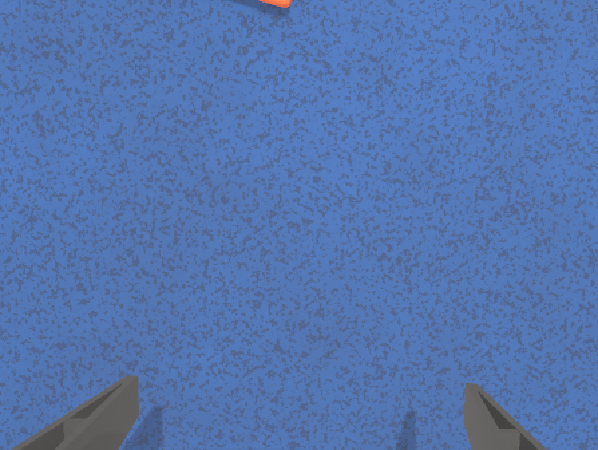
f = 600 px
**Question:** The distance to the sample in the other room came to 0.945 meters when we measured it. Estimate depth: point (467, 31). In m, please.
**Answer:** 0.183 meters

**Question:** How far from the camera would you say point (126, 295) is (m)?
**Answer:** 0.206 meters

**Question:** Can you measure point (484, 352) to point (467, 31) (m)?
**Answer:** 0.105 meters

